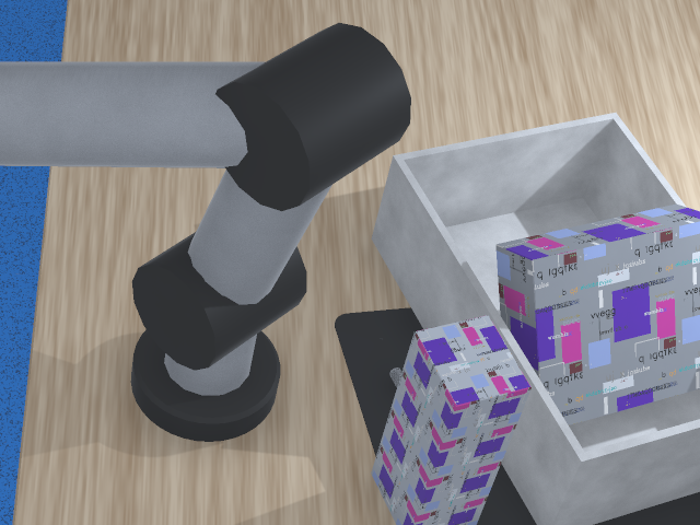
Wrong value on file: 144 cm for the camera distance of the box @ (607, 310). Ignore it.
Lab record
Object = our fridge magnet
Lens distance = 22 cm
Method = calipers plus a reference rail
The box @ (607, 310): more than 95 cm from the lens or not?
Yes.

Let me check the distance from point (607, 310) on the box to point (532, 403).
About 13 cm.

